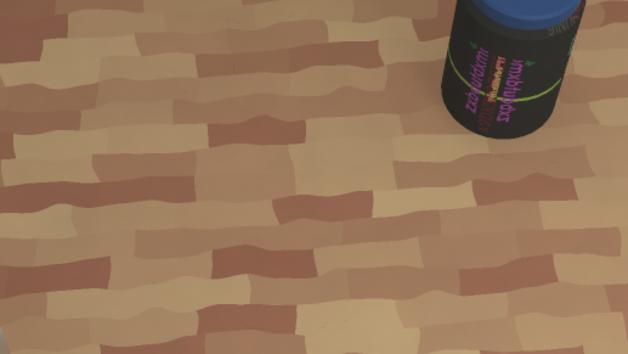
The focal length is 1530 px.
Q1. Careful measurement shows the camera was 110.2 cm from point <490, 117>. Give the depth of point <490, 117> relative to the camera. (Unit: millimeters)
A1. 1102

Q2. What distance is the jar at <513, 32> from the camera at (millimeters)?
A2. 1018

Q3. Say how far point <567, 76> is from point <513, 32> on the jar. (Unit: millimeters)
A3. 157

